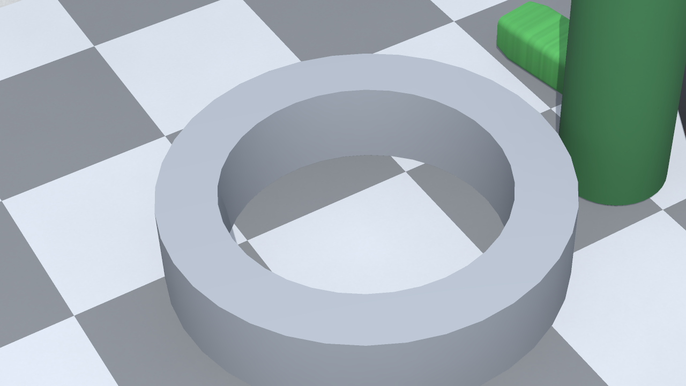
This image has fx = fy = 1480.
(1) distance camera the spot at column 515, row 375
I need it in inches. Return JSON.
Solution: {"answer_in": 14.3}
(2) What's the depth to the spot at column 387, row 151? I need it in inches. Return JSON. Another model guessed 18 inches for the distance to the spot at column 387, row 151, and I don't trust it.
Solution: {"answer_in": 16.6}
